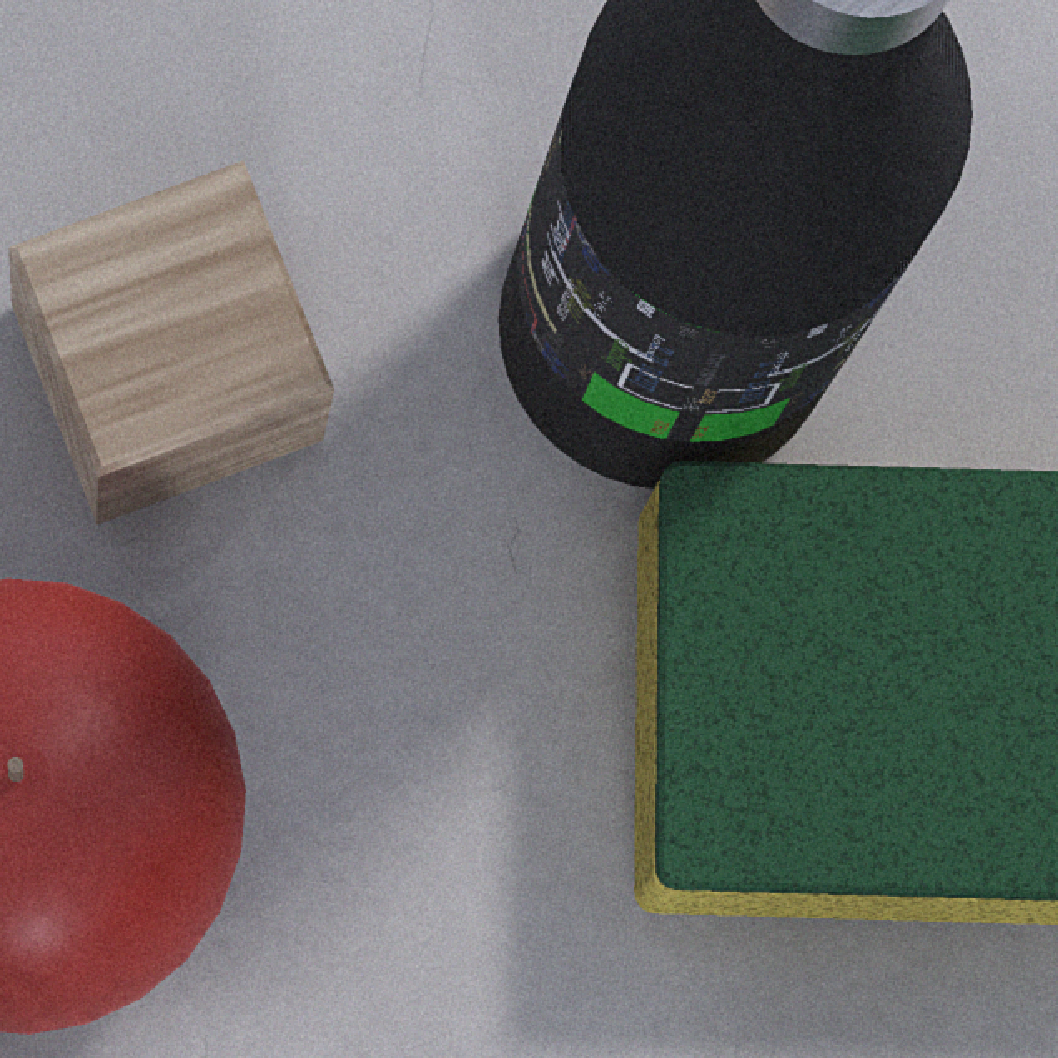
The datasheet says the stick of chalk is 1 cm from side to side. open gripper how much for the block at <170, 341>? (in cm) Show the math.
Depth ~ 85.4 cm
Edges: (45, 389), (297, 294)
Size in the image = sqrt((297 - 45)**2 + (389 - 294)**2) = 269 px
Focal length ~ 5010 px
Real size = depth * size in the image / focal length = 85.4 * 269 / 5010 = 4.6 cm
